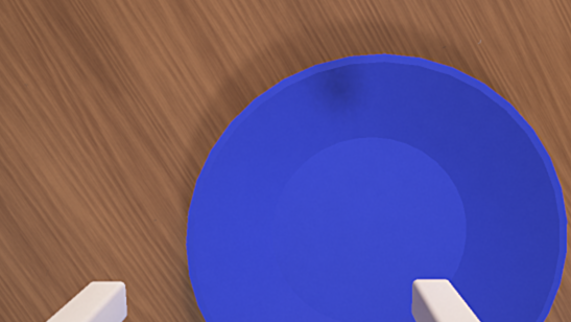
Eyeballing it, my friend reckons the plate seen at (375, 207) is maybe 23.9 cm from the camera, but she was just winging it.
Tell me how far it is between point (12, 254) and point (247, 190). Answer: ~11.7 cm.
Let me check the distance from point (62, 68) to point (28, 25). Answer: ~2.3 cm.
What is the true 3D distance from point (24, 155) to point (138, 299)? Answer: ~8.4 cm.
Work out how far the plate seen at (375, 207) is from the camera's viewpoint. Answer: ~19.9 cm.
